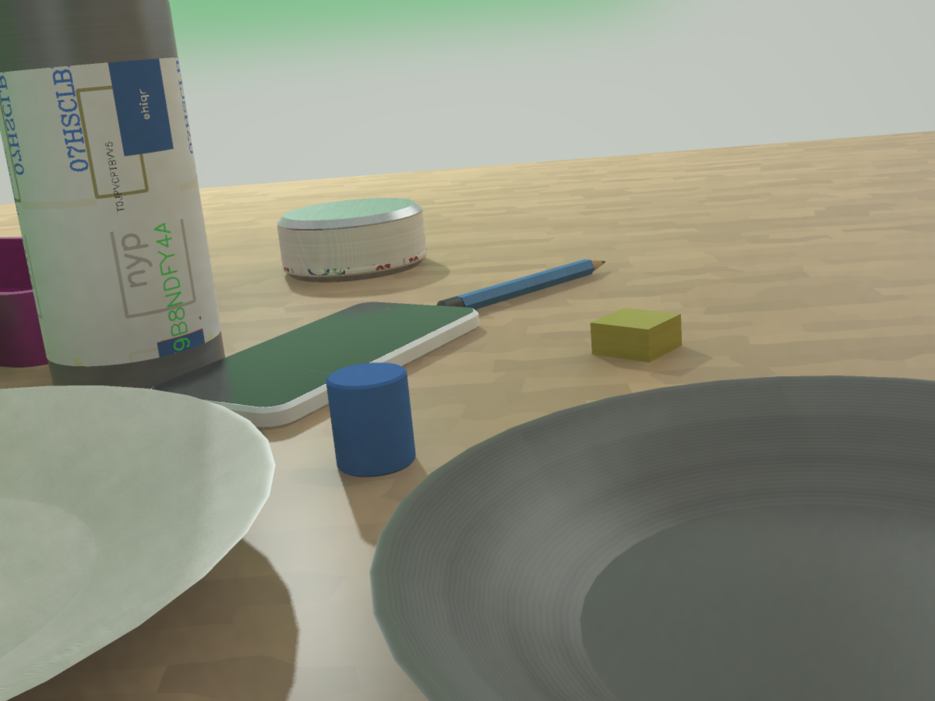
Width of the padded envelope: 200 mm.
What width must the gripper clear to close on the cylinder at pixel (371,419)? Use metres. Approximately 0.024 m
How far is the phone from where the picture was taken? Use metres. Approximately 0.424 m
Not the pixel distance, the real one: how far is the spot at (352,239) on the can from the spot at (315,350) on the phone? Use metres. Approximately 0.167 m
